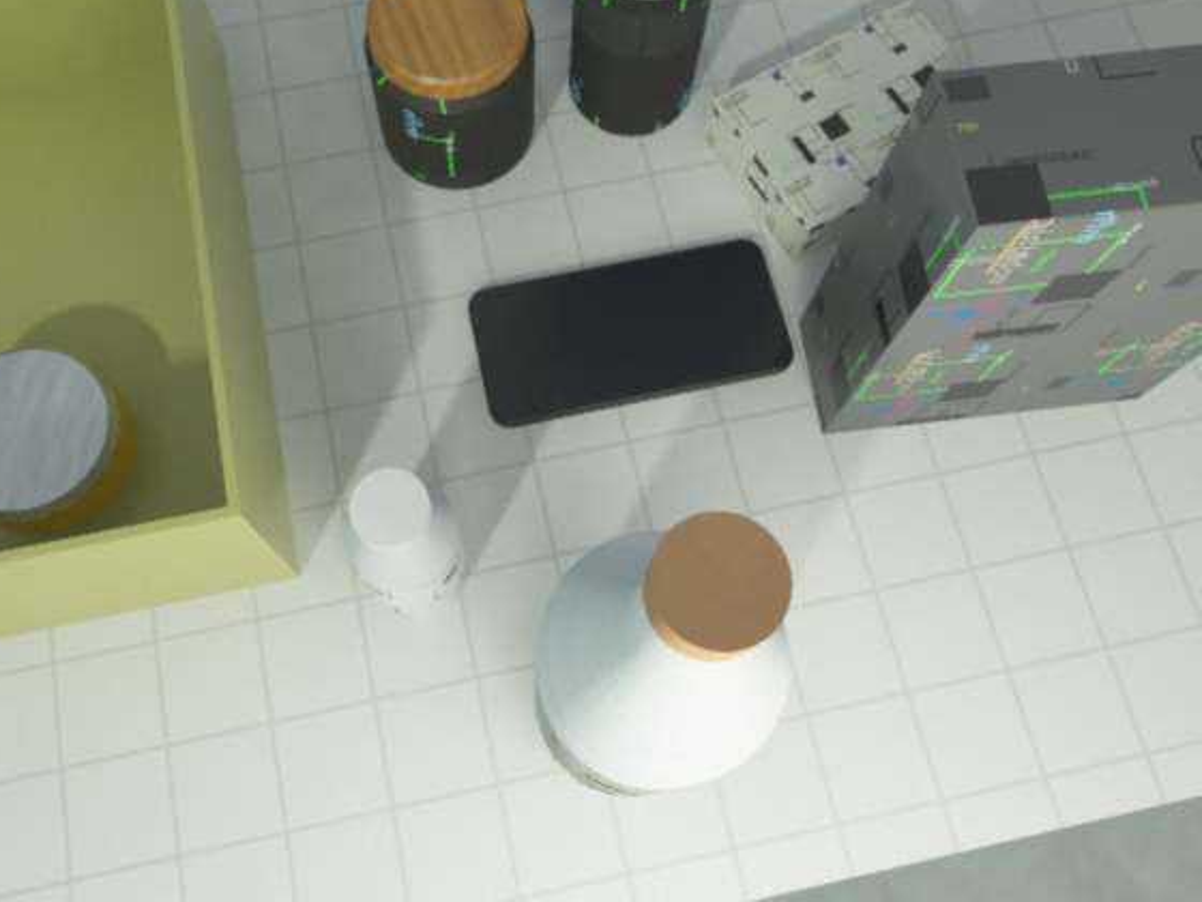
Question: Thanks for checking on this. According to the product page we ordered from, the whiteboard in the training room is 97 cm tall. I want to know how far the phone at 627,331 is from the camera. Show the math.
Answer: Physical size ≈ 15.1 cm
Edges: (480, 362), (779, 301)
Size in pixels = sqrt((779 - 480)^2 + (362 - 301)^2) = 305 px
Focal length ≈ 1190 px
Distance from the camera = focal length * physical size / size in pixels = 1190 * 15.1 / 305 = 58.9 cm
